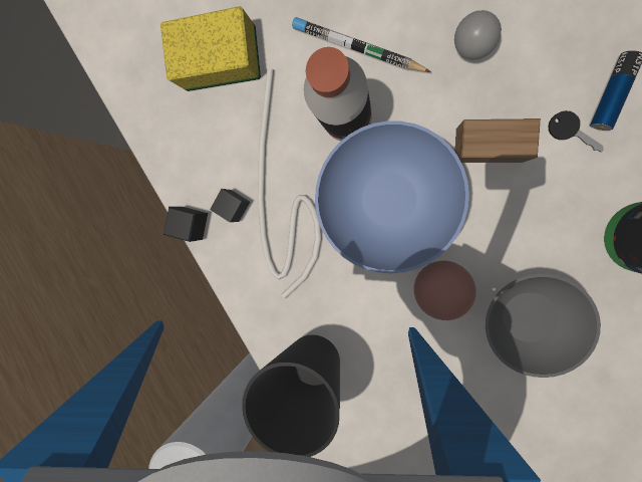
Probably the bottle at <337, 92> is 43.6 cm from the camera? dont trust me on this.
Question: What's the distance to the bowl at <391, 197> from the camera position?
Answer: 38.1 cm

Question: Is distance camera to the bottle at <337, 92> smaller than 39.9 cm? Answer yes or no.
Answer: yes

